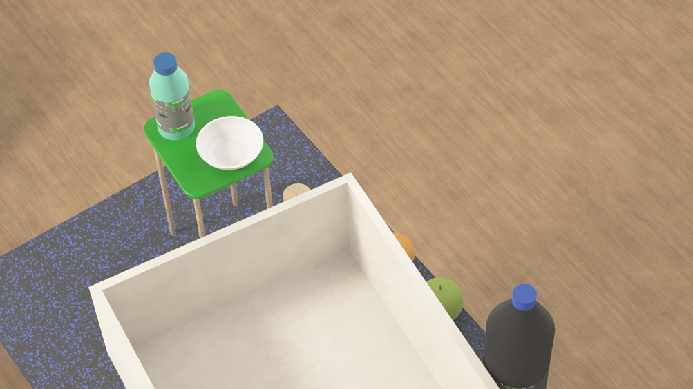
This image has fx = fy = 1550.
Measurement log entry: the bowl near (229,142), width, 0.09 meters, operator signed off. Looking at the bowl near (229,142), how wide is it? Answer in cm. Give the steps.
Real span ≈ 9.0 cm, as given
No estimate is needed, so the answer is 9.0 cm.
